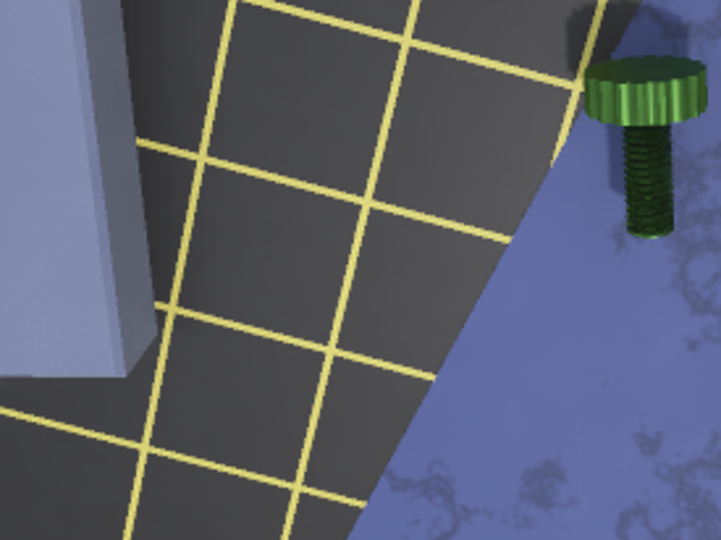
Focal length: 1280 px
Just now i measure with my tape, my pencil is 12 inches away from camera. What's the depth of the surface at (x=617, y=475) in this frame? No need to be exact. The surface at (x=617, y=475) has a depth from the camera of 9 inches.
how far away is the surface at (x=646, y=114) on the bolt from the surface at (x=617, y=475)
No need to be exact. The segment joining the surface at (x=646, y=114) on the bolt and the surface at (x=617, y=475) has a length of 3 inches.
